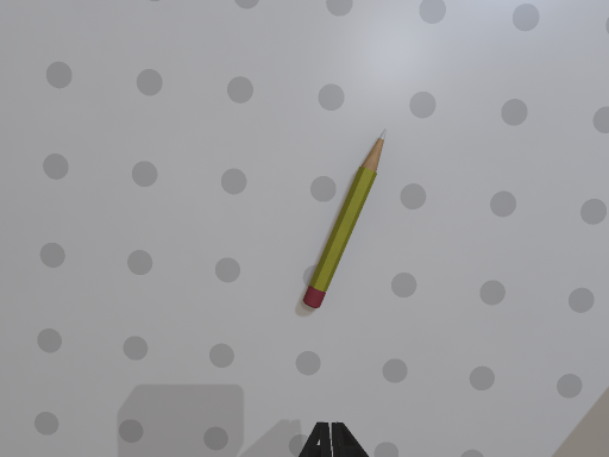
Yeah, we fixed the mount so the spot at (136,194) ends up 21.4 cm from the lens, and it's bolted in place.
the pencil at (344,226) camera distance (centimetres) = 20.4
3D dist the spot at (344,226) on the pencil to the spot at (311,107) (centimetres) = 6.6
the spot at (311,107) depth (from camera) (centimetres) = 20.9
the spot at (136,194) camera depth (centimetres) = 21.4
